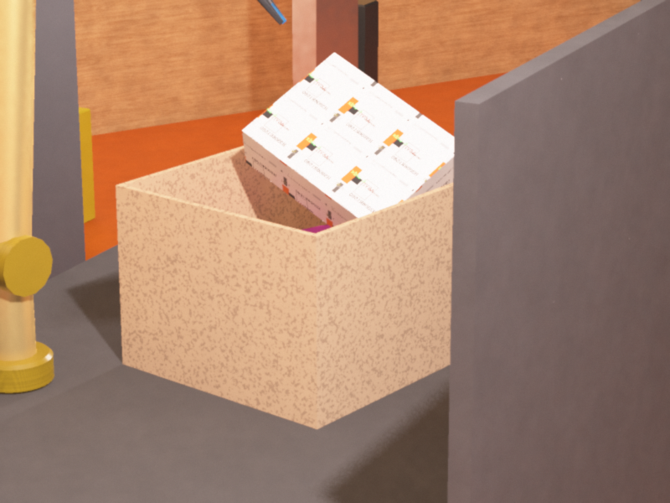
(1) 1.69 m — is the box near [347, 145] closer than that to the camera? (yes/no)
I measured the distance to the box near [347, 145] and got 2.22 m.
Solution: no
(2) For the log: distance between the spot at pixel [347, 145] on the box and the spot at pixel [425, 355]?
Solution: approximately 0.26 m
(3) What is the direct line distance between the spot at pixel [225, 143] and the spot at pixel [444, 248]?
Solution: approximately 3.42 m
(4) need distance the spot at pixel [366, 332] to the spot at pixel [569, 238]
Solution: approximately 0.5 m
